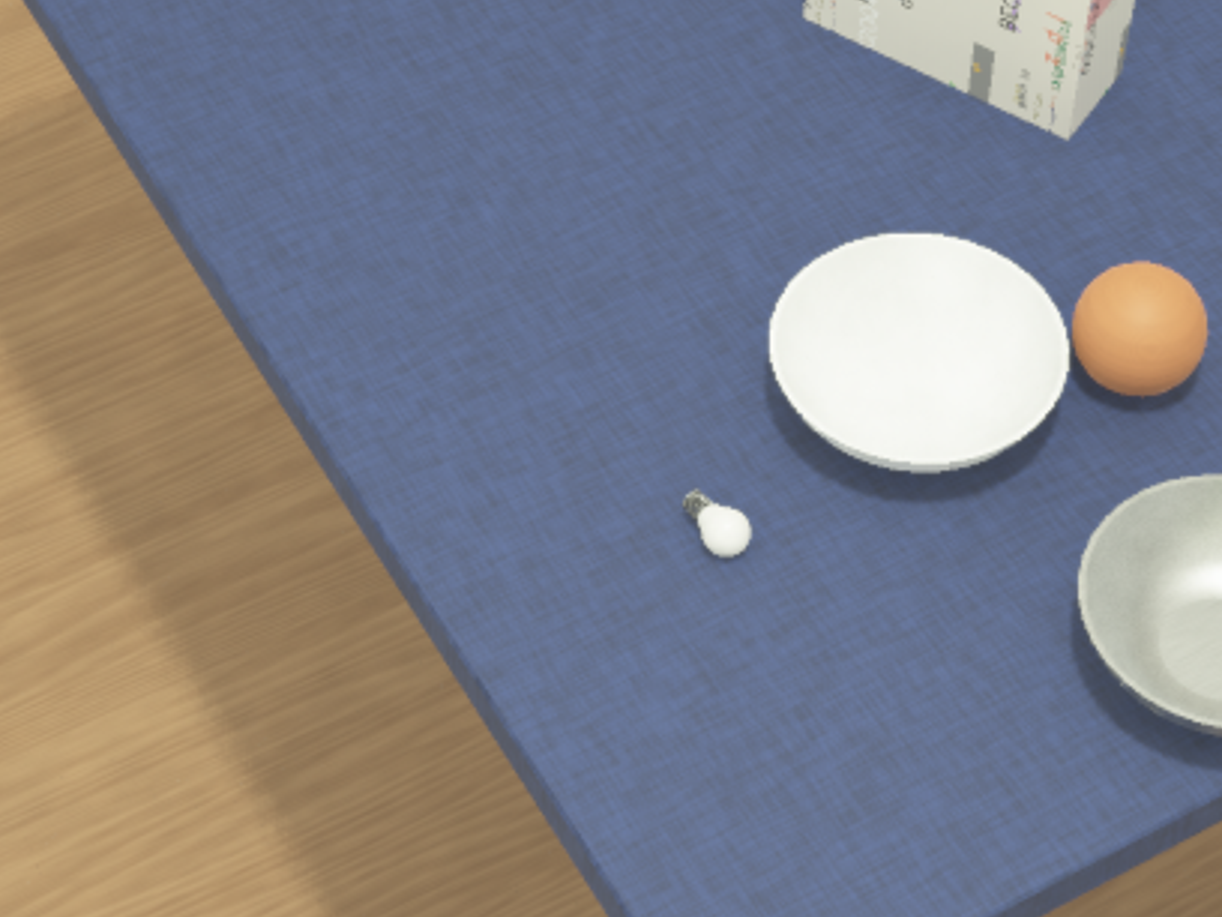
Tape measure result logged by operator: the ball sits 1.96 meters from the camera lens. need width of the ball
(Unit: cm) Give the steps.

Depth: about 196.0 cm (as stated)
Edges: (1073, 329), (1205, 329)
Size in the image = 1205 - 1073 = 132 px
Focal length: about 3130 px
Actual size = depth * size in the image / focal length = 196.0 * 132 / 3130 = 8.3 cm
